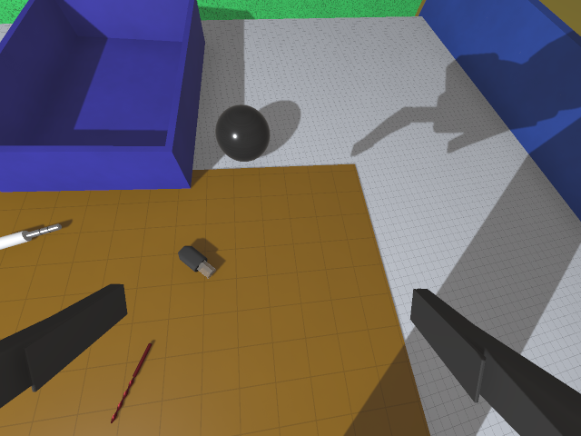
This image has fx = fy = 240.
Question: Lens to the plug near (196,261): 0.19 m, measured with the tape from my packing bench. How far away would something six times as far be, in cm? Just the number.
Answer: 114

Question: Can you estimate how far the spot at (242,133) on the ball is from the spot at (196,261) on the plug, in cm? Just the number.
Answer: 11.1

